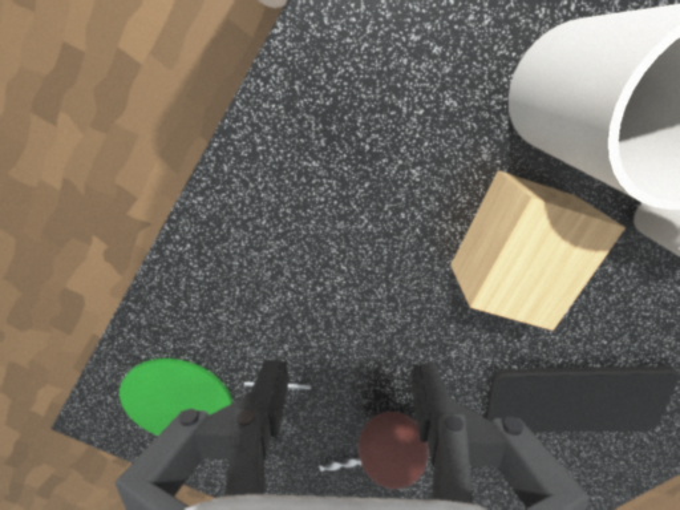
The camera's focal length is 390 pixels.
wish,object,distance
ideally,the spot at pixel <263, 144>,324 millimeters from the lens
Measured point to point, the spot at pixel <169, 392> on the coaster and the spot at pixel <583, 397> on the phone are 343 millimeters apart.
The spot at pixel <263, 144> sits 238 millimeters from the camera.
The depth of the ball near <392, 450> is 295 millimeters.
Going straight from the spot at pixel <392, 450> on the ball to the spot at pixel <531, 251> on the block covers 183 millimeters.
